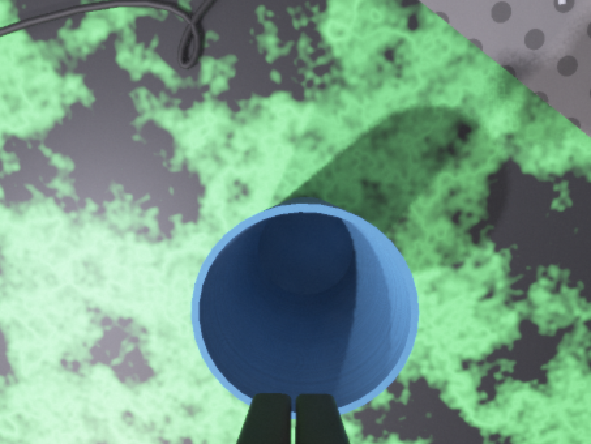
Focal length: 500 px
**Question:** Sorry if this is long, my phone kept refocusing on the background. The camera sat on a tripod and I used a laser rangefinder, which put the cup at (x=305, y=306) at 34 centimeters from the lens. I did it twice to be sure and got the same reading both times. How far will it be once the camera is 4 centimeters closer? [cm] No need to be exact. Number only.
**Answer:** 30

